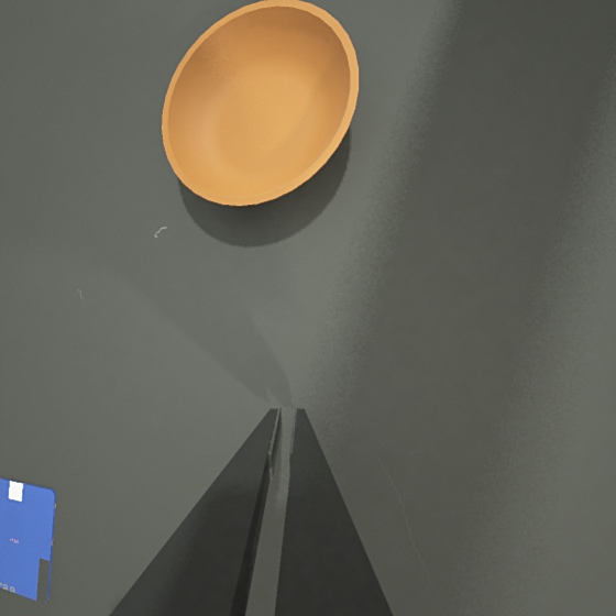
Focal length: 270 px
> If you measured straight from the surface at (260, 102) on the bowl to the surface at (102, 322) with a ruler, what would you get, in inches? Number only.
5.2
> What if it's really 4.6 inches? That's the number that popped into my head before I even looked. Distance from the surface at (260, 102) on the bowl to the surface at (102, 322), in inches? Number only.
5.2
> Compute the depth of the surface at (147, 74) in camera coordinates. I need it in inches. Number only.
5.7
